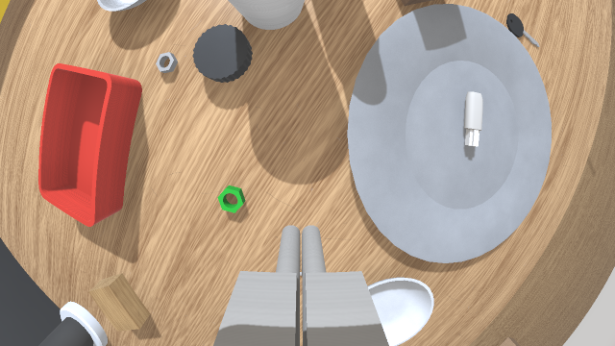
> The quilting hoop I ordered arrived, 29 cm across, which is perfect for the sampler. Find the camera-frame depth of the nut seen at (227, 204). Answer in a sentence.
Along the camera's viewing axis, the nut seen at (227, 204) is 20.8 cm out.
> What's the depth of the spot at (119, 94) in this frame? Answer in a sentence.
Along the camera's viewing axis, the spot at (119, 94) is 16 cm out.
